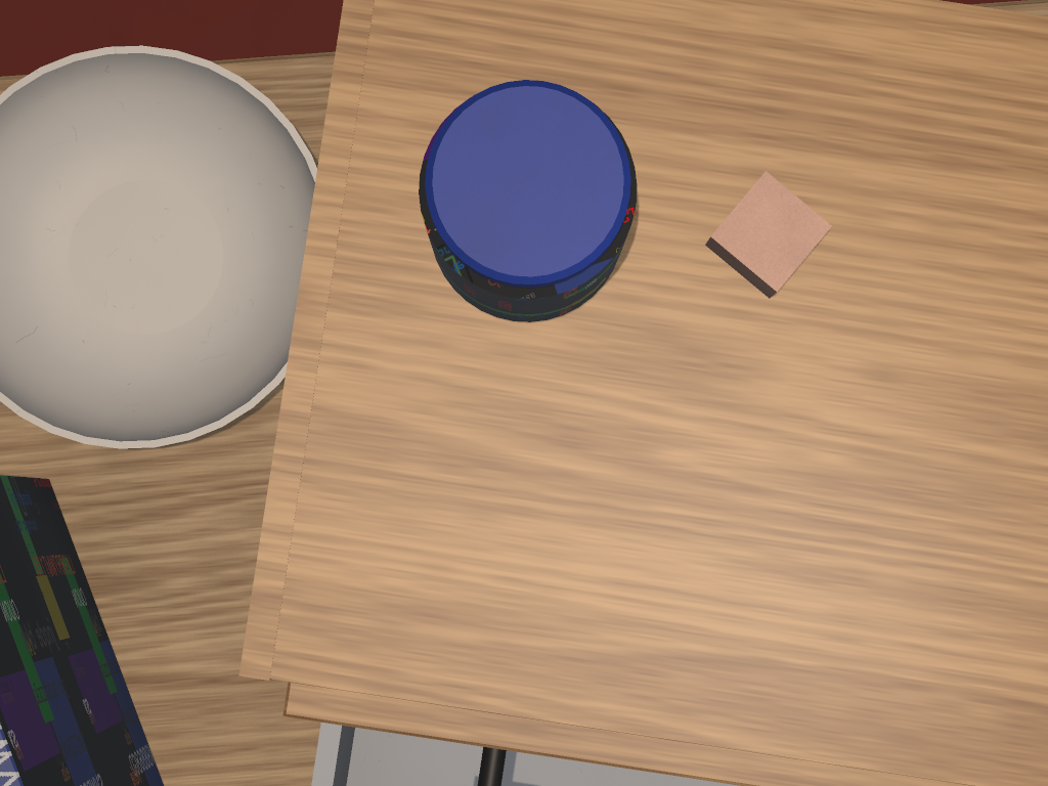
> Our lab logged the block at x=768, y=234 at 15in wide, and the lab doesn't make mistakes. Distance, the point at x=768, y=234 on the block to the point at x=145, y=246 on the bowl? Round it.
around 16in
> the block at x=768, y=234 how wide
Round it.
I think there's been a mix-up: it looks like 1in, not 15in.
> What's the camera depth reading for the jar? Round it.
around 30in
